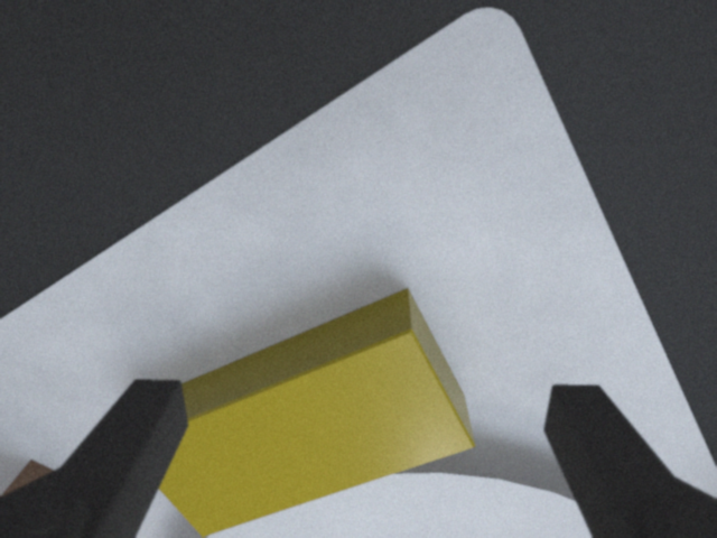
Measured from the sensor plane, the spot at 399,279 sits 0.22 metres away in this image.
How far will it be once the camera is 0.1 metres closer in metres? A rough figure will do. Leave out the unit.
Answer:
0.12
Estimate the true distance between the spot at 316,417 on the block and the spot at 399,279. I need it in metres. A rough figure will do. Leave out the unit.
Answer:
0.07
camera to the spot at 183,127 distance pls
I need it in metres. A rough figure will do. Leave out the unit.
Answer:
0.2
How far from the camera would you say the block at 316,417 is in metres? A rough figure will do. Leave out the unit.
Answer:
0.21
